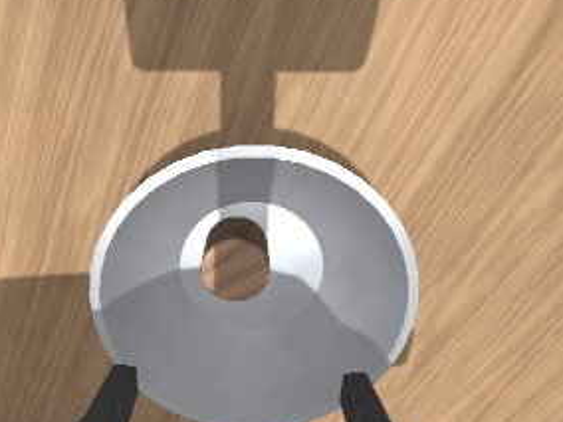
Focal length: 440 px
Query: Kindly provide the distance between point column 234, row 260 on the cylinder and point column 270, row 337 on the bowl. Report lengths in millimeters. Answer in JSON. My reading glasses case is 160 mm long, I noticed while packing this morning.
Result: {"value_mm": 49}
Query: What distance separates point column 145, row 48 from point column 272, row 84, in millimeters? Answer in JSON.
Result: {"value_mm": 41}
